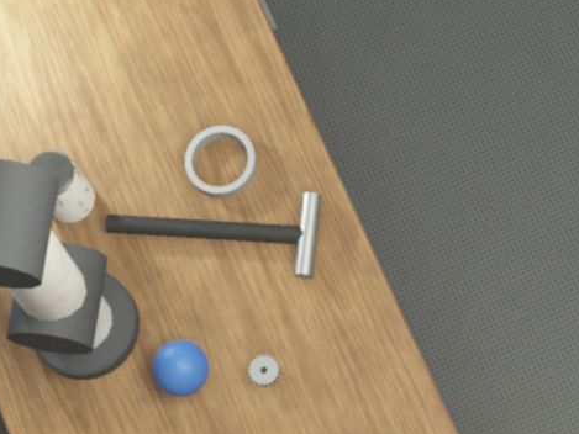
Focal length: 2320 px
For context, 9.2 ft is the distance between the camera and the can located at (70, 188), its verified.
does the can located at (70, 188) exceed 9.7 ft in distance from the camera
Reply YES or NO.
NO
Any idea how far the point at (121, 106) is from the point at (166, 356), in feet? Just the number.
1.2
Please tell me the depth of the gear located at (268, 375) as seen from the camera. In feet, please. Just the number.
9.2
